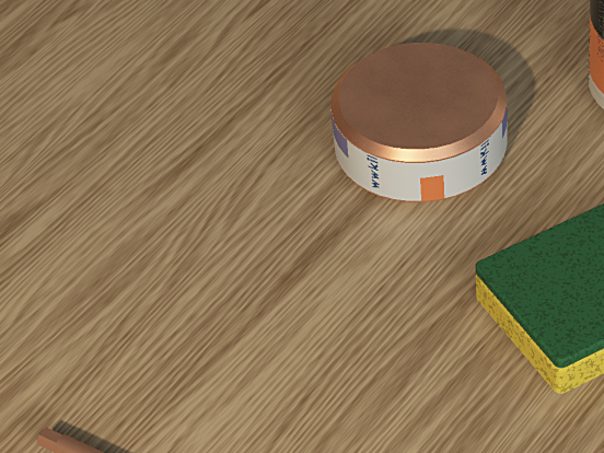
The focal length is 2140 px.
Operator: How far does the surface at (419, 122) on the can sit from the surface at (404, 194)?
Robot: The distance from the surface at (419, 122) on the can to the surface at (404, 194) is 1.4 inches.
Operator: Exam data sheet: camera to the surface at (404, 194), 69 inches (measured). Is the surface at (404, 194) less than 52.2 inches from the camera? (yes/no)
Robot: no
